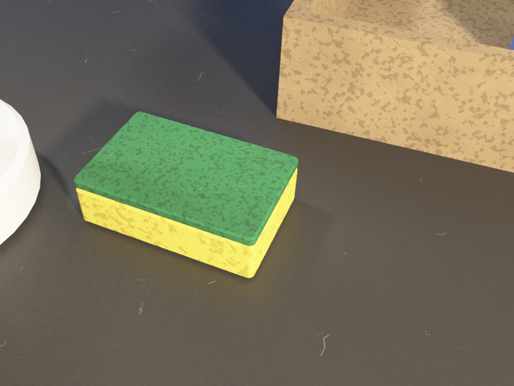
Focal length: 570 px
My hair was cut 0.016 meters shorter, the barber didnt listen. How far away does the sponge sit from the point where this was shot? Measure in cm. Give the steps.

True size ≈ 10.8 cm
Edges: (95, 154), (282, 220)
Apparent size = √((282 − 95)² + (220 − 154)²) = 198 px
Depth = focal length × true size ÷ apparent size = 570 × 10.8 ÷ 198 = 31.1 cm
